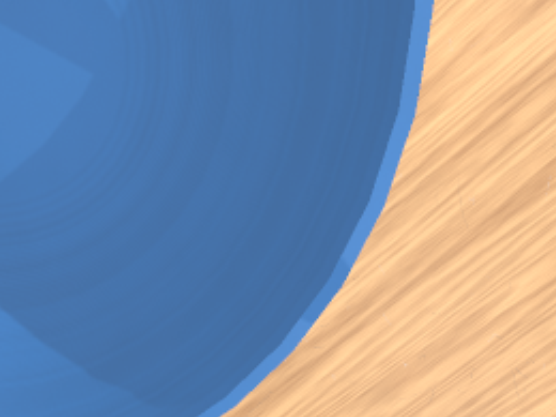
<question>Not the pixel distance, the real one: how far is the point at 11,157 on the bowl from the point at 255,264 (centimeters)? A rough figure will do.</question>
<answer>8 centimeters</answer>
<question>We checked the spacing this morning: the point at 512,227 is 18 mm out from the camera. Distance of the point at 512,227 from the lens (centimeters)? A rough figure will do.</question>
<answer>That 18 mm doesn't fit this picture. I'd estimate 18 centimeters.</answer>
